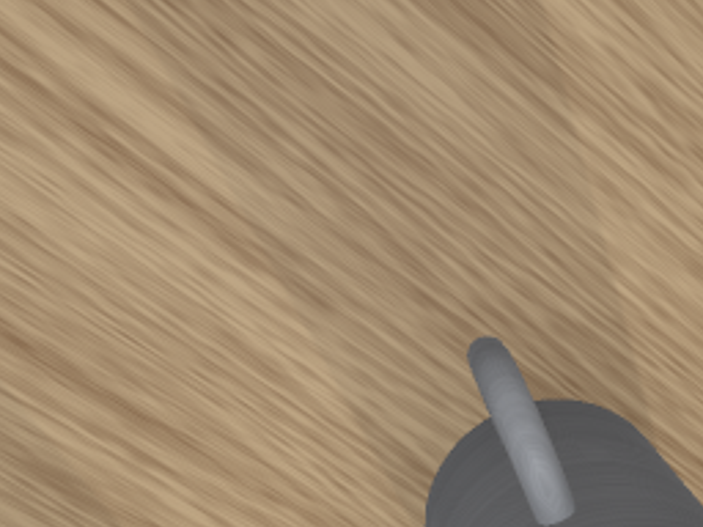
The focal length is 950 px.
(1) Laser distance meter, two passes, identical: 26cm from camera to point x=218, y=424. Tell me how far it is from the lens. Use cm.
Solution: 26cm
